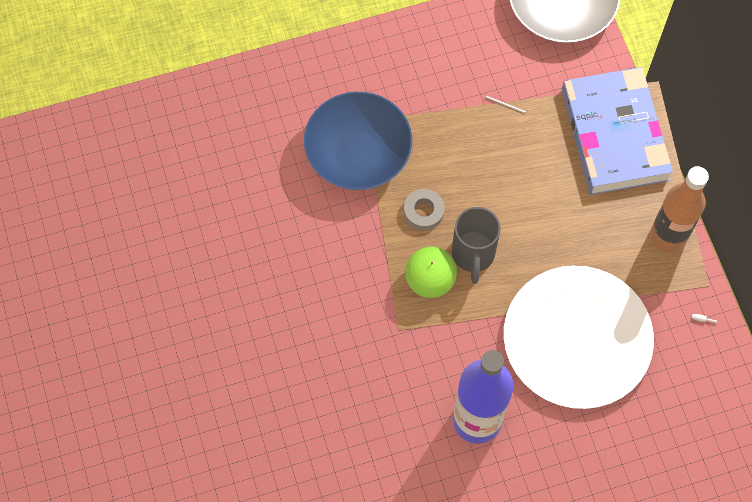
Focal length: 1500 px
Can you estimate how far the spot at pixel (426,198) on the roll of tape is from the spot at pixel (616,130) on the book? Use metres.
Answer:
roughly 0.33 m
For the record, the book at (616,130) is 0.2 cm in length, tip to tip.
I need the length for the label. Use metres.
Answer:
That 0.2 cm doesn't fit this picture. I'd estimate 0.2 m.
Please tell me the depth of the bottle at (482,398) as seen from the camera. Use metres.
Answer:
roughly 2.08 m
